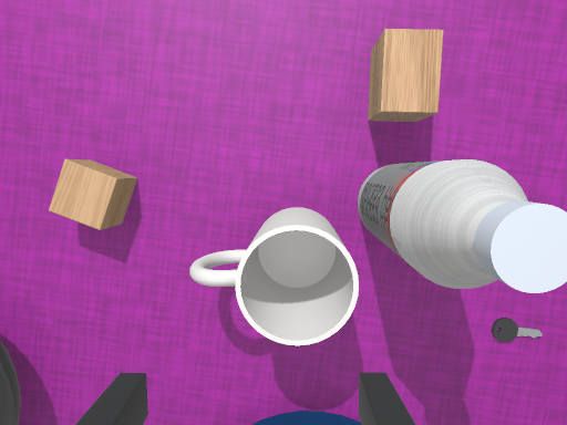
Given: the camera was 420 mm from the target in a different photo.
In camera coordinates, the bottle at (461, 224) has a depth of 165 mm.
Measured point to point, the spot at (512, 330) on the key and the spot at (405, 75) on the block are 222 mm apart.
